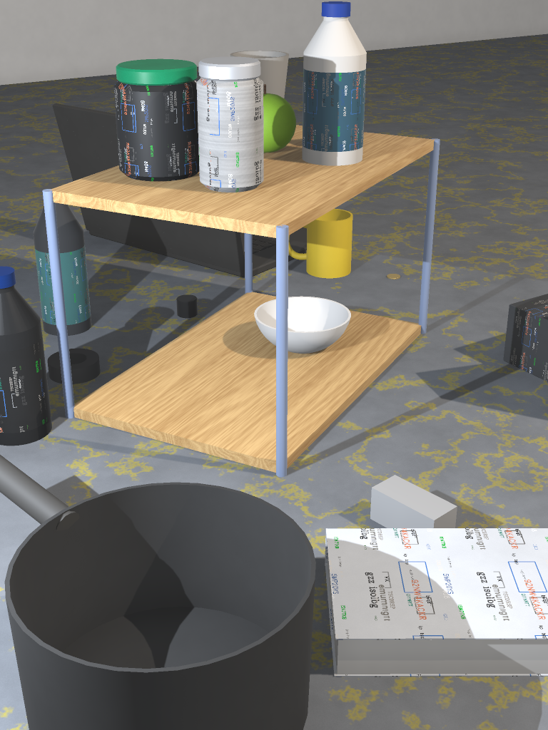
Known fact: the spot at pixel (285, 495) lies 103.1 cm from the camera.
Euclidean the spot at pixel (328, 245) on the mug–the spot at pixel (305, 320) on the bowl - 26.3 cm.
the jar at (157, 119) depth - 107.1 cm.
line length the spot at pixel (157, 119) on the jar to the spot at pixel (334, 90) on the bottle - 21.5 cm.
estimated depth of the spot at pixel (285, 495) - 103.1 cm.
